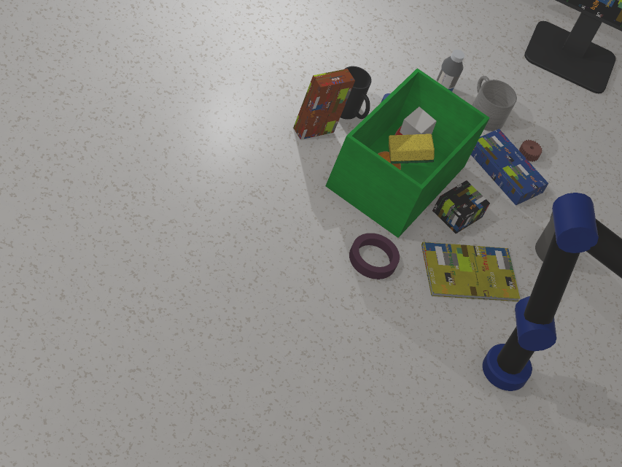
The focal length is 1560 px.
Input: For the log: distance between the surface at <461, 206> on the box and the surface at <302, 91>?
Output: 0.47 m
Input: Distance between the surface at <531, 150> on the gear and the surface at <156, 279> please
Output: 1.01 m
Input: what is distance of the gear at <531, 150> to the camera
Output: 3.66 m
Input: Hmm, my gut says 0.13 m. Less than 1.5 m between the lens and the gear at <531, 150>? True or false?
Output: false
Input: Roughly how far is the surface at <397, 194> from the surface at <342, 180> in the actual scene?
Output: 0.14 m
